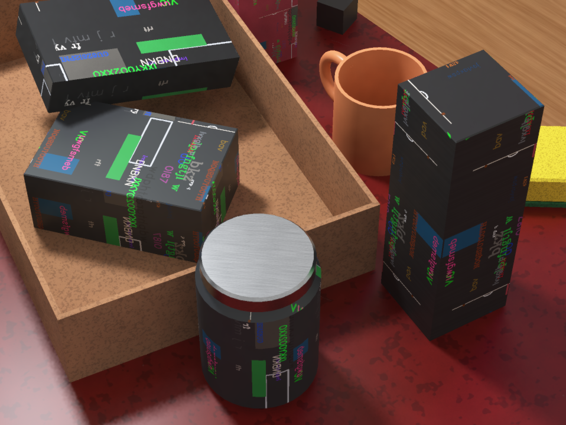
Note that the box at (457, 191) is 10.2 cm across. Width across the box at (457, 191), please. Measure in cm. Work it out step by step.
Real size = 10.2 cm (from the question)
Answer: 10.2 cm
